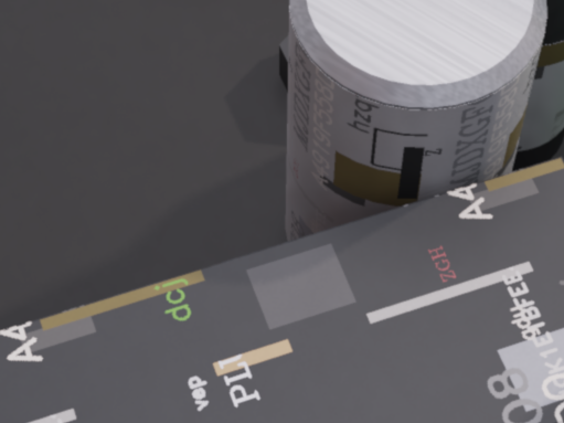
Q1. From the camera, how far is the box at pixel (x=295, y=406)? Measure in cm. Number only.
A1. 40.5

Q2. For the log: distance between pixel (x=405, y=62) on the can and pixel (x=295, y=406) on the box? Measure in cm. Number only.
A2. 8.9

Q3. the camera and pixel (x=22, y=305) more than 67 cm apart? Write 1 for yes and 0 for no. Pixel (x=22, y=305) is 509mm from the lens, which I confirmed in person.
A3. 0

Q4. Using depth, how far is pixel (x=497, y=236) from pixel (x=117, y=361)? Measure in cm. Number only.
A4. 10.3

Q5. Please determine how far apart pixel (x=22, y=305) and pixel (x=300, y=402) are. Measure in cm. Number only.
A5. 13.5

